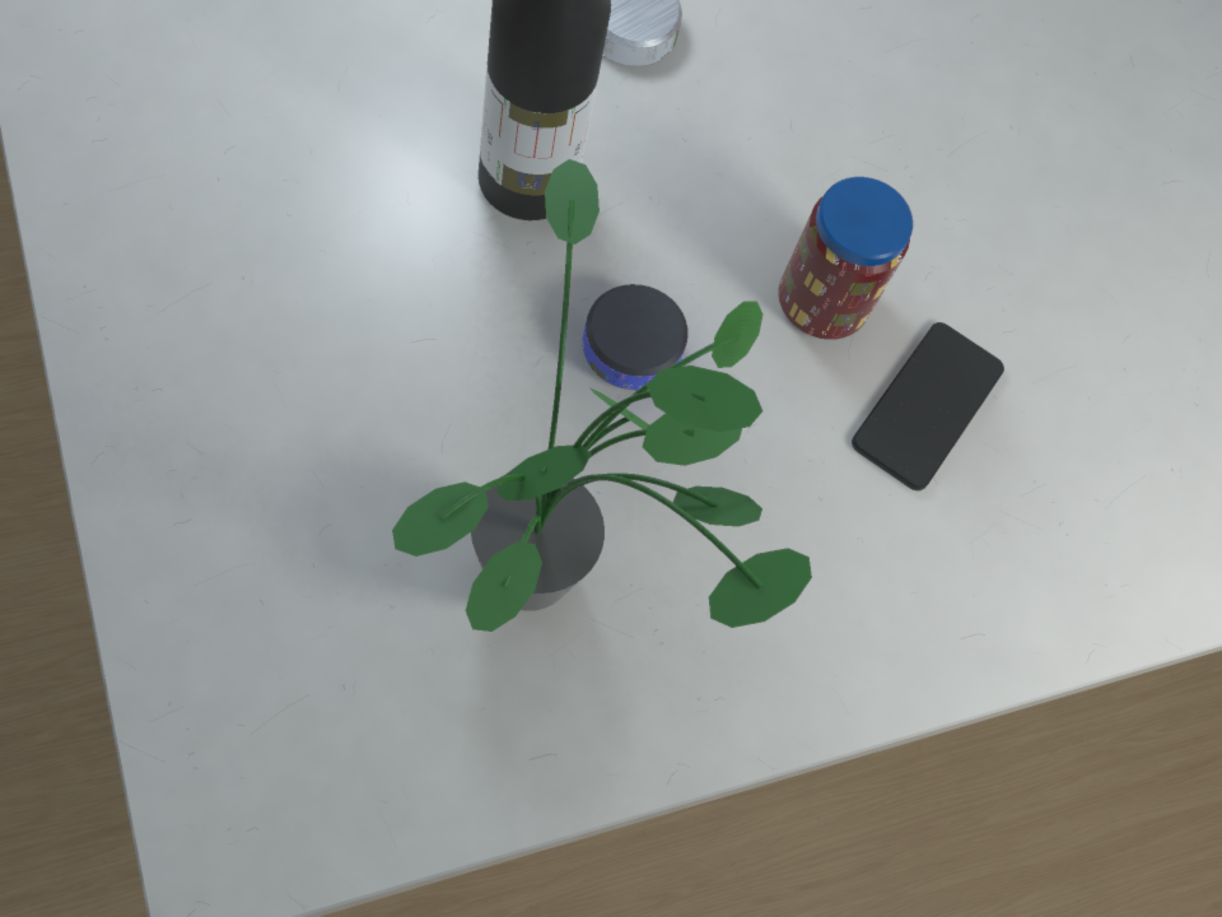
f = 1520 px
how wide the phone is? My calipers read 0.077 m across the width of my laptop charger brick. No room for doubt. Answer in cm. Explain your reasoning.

Distance from the camera: about 128.3 cm
Endpoints: (892, 382), (963, 429)
Size in the image = sqrt((963 - 892)^2 + (429 - 382)^2) = 85 px
Physical size = distance from the camera * size in the image / focal length = 128.3 * 85 / 1520 = 7.2 cm
